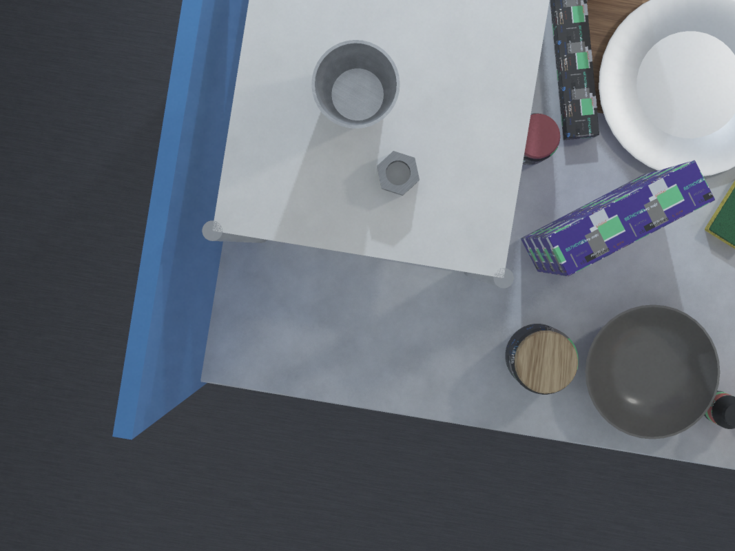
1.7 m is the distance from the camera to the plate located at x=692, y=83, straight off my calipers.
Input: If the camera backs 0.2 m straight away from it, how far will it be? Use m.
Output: 1.9 m.
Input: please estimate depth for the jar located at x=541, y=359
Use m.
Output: Approx. 1.61 m.
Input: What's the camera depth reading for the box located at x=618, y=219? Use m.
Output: Approx. 1.42 m.
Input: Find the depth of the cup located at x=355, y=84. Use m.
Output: Approx. 1.23 m.
